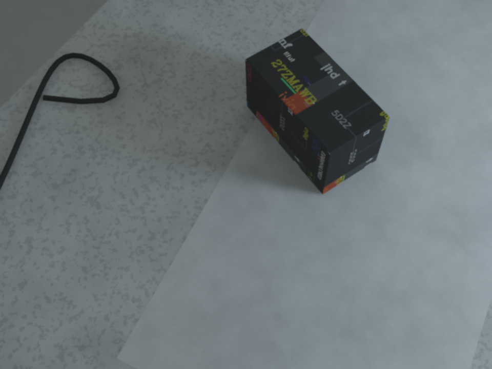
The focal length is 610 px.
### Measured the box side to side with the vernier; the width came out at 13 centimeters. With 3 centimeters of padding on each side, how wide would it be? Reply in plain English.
That would be 19 centimeters.

